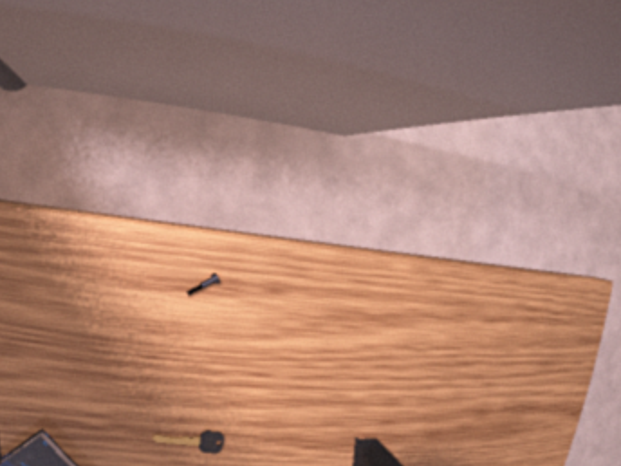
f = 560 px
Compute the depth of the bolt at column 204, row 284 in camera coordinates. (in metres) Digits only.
0.362

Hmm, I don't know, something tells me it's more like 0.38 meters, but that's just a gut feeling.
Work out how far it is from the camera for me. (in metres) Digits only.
0.362

